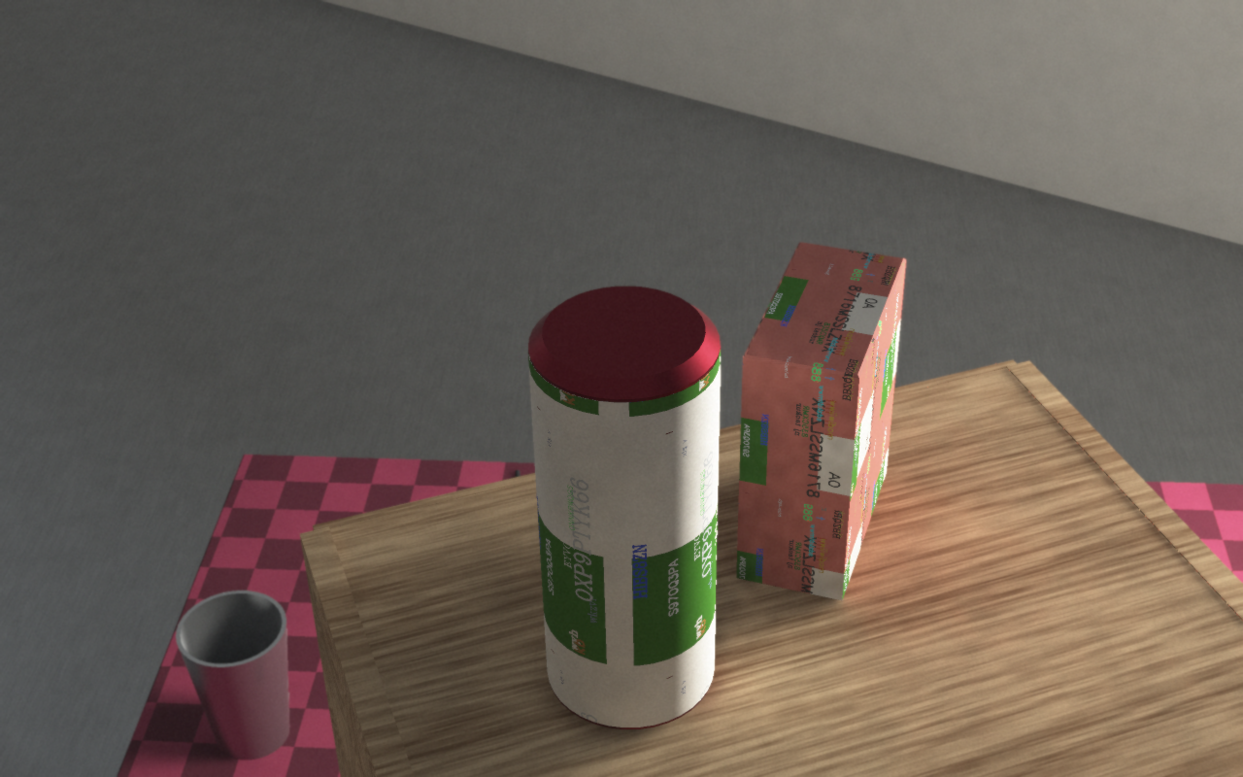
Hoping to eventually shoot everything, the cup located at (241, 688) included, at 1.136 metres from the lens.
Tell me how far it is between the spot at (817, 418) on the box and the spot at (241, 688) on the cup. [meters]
0.751 metres
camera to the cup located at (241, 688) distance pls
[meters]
1.191 metres
